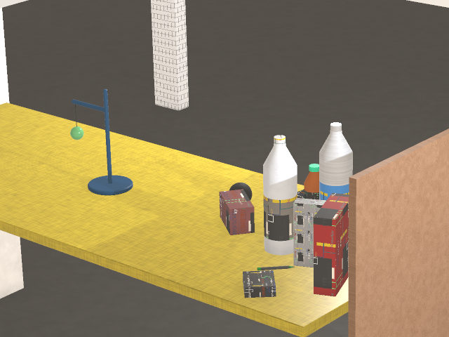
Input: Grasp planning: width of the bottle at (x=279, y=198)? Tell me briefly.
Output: The bottle at (x=279, y=198): about 9cm.
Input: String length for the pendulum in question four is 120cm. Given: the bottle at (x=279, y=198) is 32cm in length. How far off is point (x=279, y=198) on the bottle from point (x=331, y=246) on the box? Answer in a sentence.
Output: I get 28cm.
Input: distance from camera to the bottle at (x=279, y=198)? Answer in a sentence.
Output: The depth is 399cm.
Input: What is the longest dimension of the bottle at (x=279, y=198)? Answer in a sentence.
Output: I'll go with the given 32cm.
